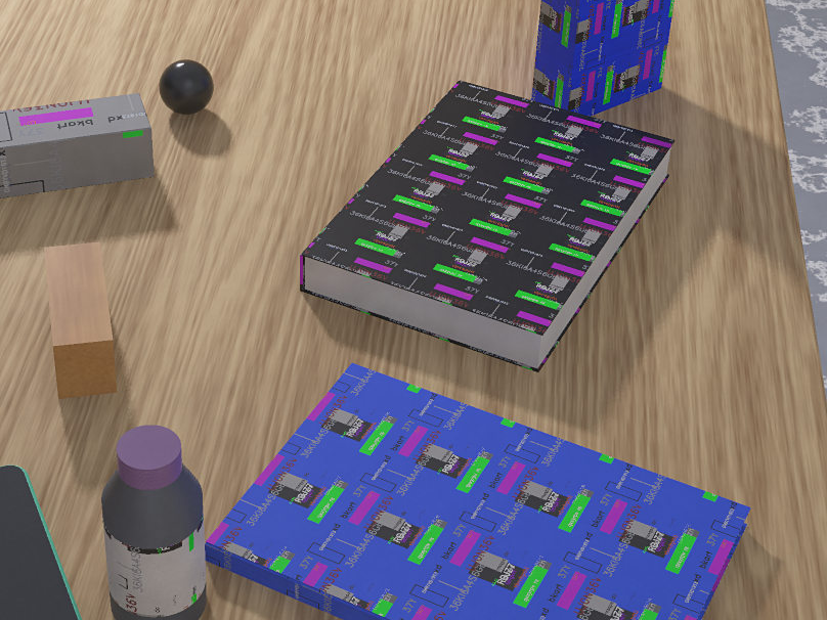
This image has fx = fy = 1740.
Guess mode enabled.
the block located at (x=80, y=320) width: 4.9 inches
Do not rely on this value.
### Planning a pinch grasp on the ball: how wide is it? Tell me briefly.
Close to 1.5 inches.

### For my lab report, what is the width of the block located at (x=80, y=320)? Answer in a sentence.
I'd say 1.3 inches.

